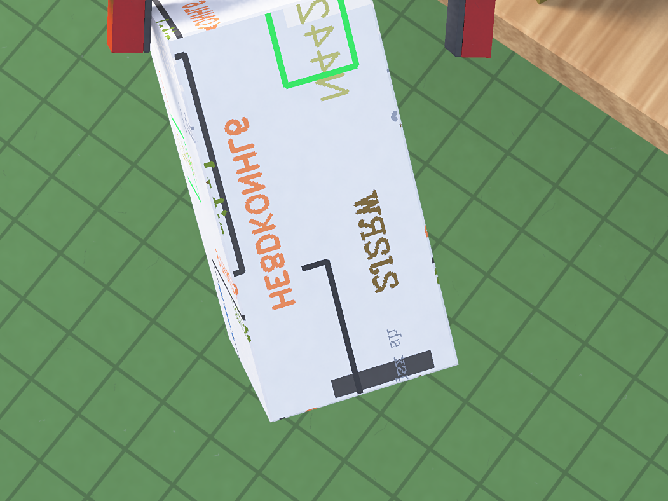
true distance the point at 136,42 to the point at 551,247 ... 118.9 centimetres
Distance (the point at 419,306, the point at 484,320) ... 113.9 centimetres
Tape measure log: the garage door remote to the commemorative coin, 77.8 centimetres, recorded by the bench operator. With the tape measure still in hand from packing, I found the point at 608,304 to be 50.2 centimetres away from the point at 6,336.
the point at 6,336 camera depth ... 191.5 centimetres
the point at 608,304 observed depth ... 192 centimetres
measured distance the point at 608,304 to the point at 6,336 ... 50.2 centimetres
